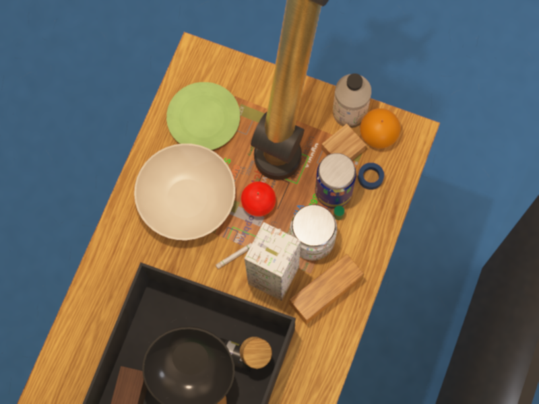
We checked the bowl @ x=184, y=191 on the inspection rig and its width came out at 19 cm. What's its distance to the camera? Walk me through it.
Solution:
Actual size ≈ 19.0 cm (as stated)
Edges: (135, 191), (234, 191)
Size in the image = 234 − 135 = 99 px
Focal length ≈ 1100 px
Distance = focal length × actual size ÷ size in the image = 1100 × 19.0 ÷ 99 = 211.1 cm
